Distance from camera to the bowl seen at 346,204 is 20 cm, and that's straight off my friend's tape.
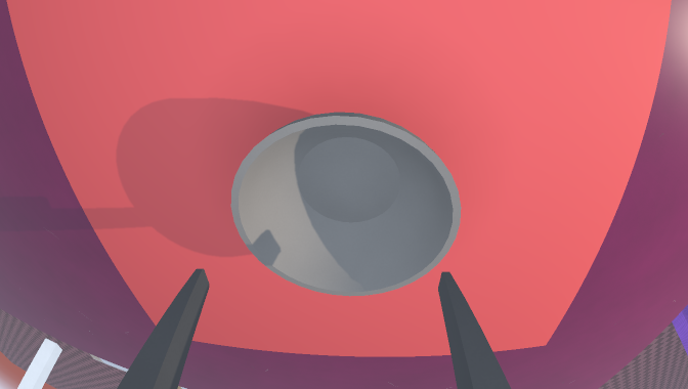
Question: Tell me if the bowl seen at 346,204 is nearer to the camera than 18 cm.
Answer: no

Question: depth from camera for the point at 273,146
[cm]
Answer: 16

